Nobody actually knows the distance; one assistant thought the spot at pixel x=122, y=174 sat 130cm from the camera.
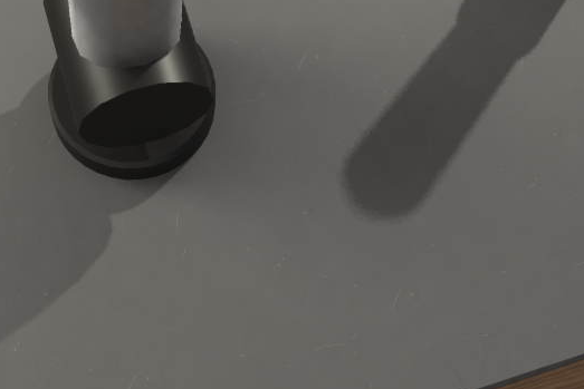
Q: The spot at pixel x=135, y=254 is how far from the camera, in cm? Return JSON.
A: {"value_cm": 103.5}
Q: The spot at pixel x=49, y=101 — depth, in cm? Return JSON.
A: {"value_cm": 104.2}
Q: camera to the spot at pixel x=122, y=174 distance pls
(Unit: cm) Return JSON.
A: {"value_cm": 104.1}
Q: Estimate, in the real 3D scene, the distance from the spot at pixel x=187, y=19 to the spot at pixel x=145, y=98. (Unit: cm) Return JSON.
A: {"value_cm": 8.1}
